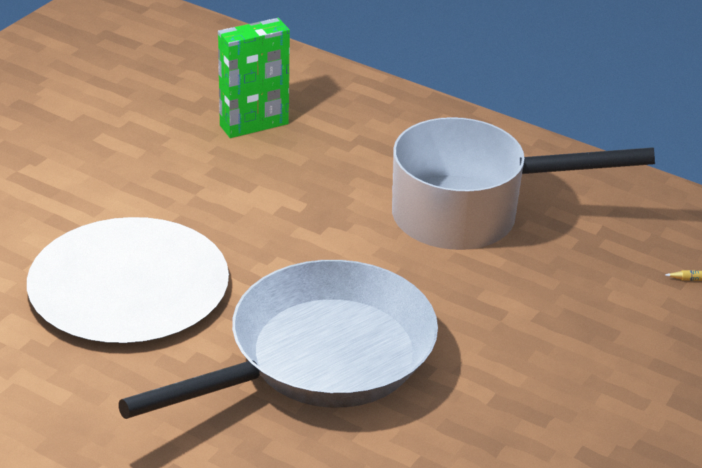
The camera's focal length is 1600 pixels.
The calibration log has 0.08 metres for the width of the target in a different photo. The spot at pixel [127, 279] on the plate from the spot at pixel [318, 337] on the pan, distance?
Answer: Straight line: 0.26 metres.
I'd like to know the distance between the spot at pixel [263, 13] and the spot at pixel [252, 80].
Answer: That's roughly 1.91 metres.
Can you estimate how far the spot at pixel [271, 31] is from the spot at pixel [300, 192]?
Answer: Estimated: 0.23 metres.
